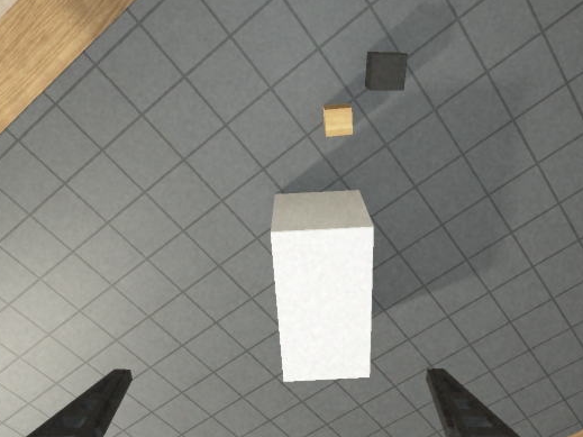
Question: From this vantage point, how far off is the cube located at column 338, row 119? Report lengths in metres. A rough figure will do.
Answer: About 0.37 m

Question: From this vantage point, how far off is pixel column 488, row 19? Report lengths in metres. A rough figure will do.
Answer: About 0.35 m

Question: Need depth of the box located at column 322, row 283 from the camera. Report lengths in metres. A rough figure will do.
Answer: About 0.36 m

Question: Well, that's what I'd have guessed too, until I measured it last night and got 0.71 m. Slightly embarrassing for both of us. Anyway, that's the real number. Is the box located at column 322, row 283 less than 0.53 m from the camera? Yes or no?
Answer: No

